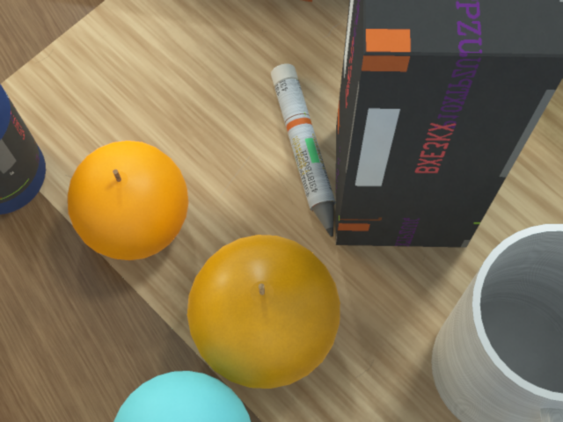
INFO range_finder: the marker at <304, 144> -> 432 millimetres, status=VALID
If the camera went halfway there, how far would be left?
216 millimetres
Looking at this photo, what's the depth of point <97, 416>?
~402 millimetres
